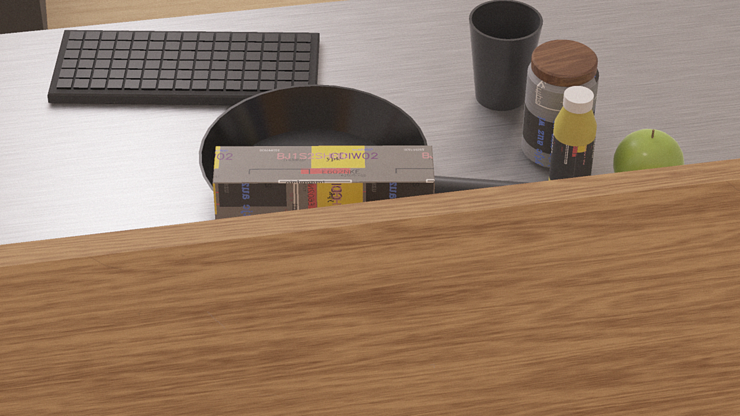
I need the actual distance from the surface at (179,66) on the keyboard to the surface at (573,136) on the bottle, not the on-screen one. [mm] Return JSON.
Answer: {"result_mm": 480}
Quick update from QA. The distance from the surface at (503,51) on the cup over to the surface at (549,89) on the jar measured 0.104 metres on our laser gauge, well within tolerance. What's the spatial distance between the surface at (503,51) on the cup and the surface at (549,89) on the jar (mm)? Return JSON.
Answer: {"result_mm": 104}
